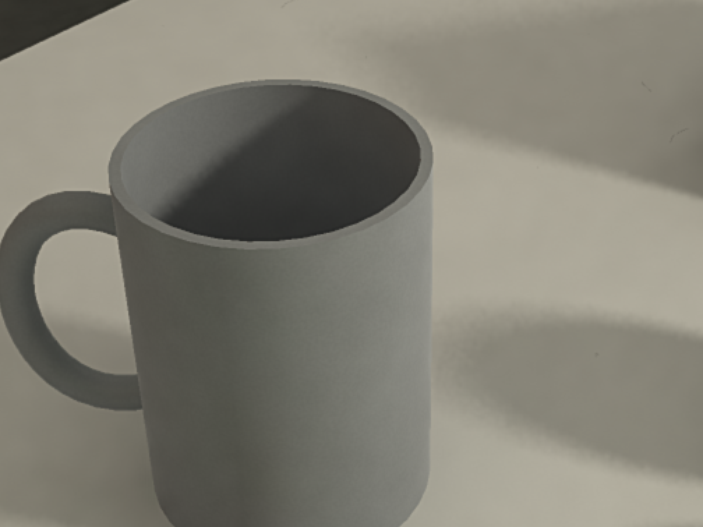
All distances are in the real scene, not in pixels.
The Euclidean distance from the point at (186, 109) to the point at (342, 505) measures 11 centimeters.
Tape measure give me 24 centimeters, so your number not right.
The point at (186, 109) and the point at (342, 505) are 24 centimeters apart.
